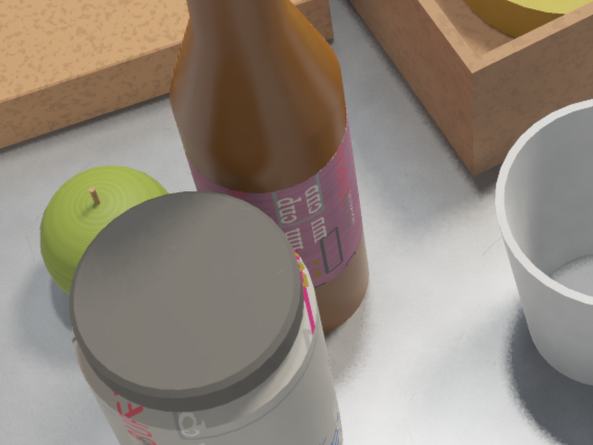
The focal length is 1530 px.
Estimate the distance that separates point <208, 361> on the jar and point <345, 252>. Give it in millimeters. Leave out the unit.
122
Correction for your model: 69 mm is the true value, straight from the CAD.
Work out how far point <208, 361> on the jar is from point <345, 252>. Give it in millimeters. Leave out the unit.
69
